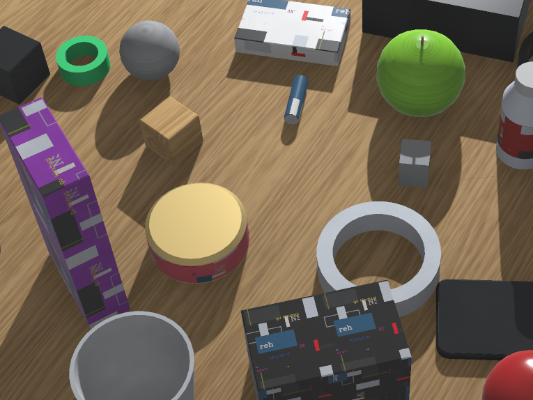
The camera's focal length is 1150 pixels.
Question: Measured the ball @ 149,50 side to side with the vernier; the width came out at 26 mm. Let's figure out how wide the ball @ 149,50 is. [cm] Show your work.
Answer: Actual span = 2.6 cm, as given
So the width is 2.6 cm.
